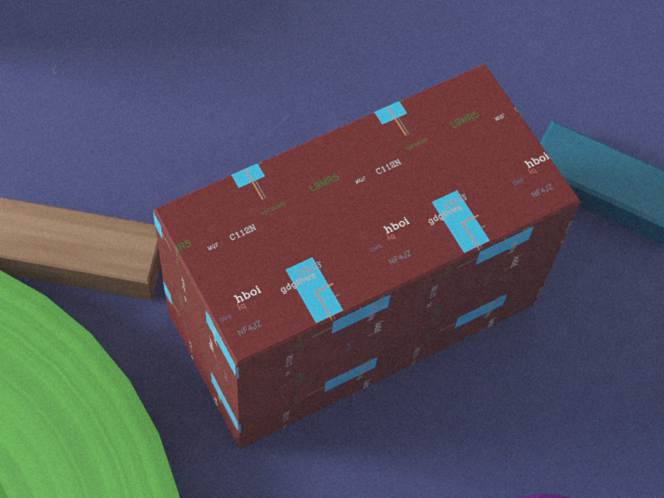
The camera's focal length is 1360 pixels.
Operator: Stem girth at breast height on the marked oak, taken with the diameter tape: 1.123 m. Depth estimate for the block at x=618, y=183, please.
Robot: 0.523 m
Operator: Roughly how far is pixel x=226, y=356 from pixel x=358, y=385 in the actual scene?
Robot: 0.082 m
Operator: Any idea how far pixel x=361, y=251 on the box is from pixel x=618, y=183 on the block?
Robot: 0.14 m
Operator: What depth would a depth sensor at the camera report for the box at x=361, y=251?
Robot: 0.429 m
